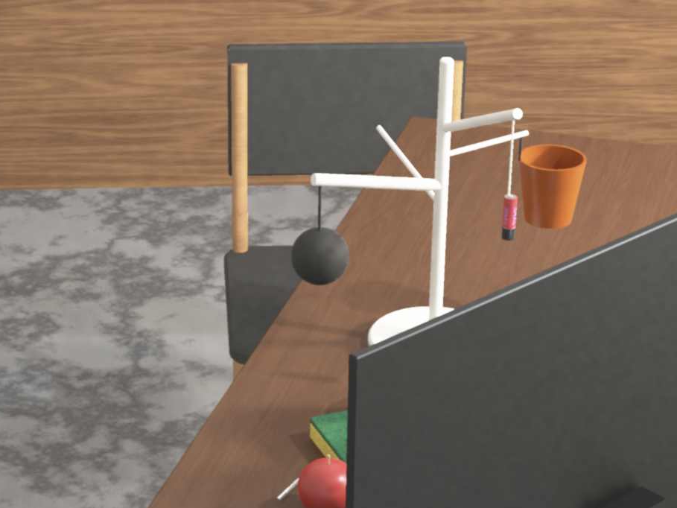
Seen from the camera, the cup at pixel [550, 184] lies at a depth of 2.34 m.
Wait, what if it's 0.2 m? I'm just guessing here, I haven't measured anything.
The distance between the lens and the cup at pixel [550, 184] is 2.34 m.
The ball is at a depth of 2.26 m.
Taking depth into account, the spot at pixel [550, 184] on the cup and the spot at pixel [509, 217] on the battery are 0.17 m apart.
